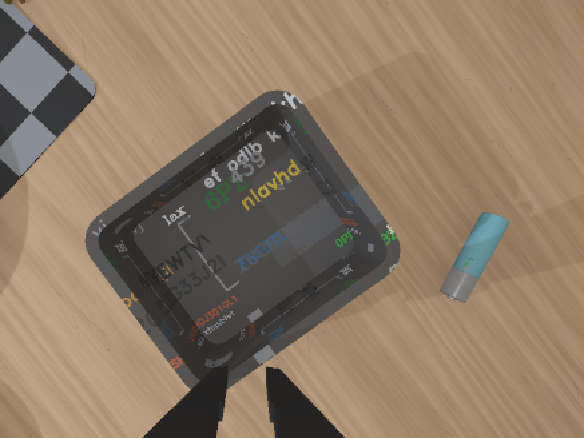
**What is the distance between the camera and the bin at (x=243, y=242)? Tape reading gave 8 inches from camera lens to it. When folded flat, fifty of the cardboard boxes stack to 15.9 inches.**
8 inches

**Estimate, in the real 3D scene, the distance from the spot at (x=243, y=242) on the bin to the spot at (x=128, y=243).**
2.5 inches

